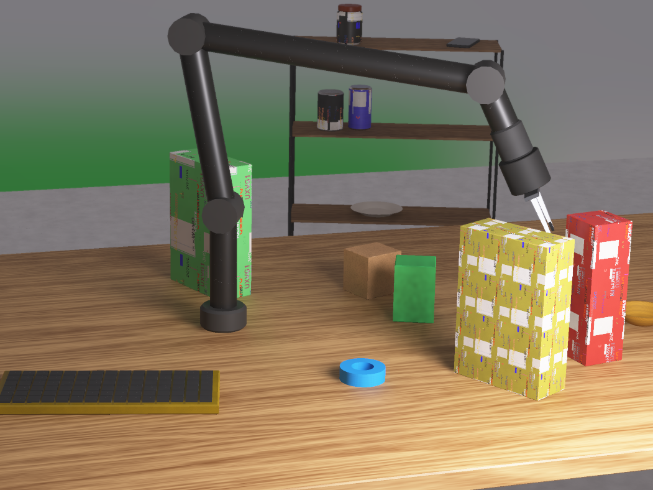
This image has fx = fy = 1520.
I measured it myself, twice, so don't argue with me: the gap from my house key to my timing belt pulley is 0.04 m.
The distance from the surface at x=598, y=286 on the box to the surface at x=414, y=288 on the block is 0.31 m.
